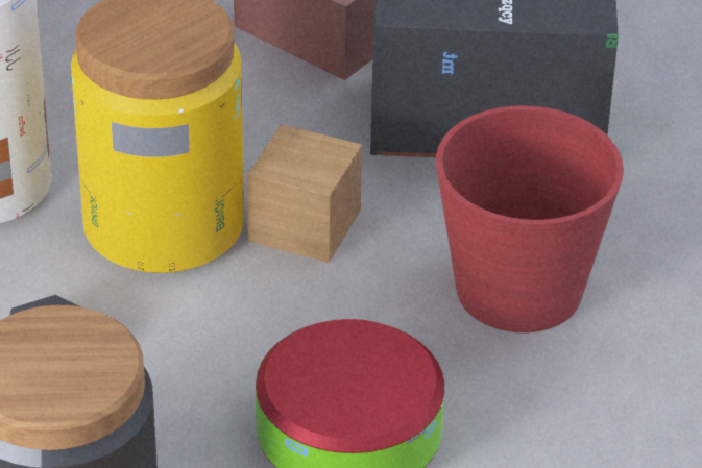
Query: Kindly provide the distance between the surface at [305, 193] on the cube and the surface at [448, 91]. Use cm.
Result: roughly 10.6 centimetres
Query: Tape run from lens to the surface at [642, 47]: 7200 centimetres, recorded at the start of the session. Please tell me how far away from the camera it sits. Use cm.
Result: It looks closer to 131.4 centimetres, so I'd double-check that 7200 centimetres.
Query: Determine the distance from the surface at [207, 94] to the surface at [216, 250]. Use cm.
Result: Approximately 9.5 centimetres.
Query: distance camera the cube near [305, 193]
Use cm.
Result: Its depth is about 115 centimetres.
